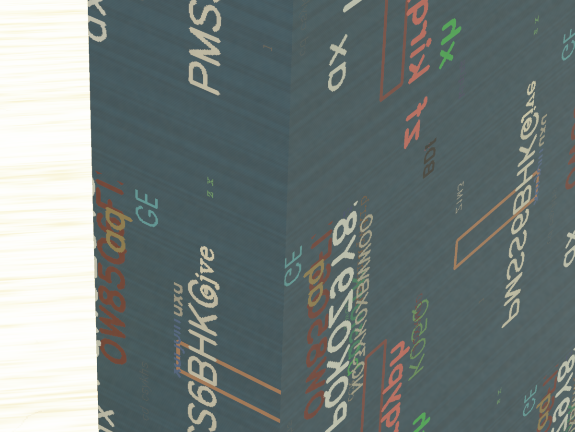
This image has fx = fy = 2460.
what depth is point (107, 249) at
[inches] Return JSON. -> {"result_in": 20.9}
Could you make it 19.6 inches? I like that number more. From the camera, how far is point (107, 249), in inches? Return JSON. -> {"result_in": 20.9}
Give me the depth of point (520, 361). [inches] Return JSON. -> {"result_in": 24.6}
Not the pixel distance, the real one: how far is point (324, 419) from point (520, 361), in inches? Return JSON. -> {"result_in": 3.8}
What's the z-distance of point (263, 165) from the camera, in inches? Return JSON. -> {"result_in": 19.3}
